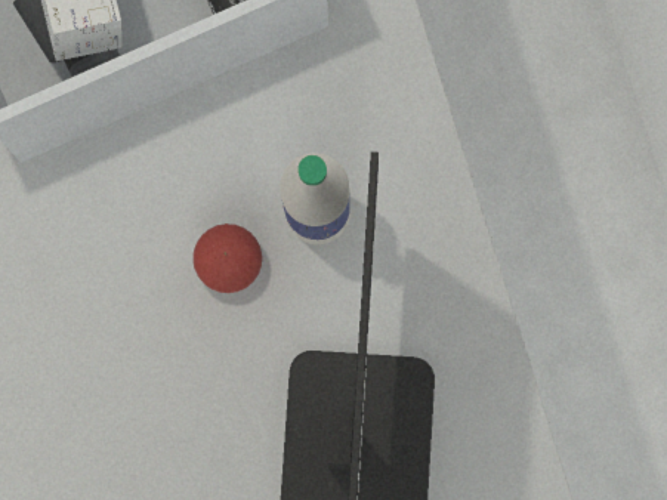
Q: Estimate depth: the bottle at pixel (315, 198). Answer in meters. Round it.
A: 2.3 m
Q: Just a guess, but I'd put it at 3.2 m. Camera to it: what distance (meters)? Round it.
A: 2.3 m
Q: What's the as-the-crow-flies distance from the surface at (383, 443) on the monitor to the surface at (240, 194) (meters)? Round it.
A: 0.3 m
